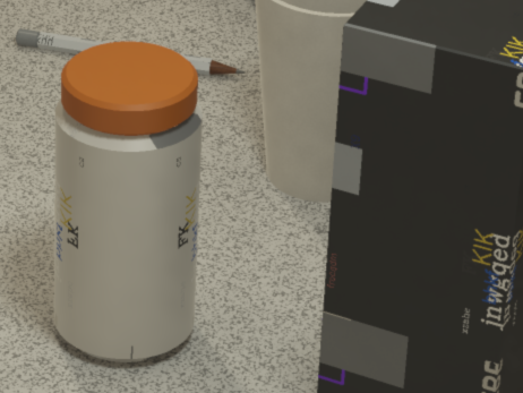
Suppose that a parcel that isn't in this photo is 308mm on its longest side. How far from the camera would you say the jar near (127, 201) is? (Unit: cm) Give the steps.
True size ≈ 14.0 cm
Edges: (122, 361), (131, 42)
Size in the image = √((131 - 122)² + (361 - 42)²) = 319 px
Focal length ≈ 2590 px
Depth = focal length × true size / size in the image = 2590 × 14.0 / 319 = 113.7 cm
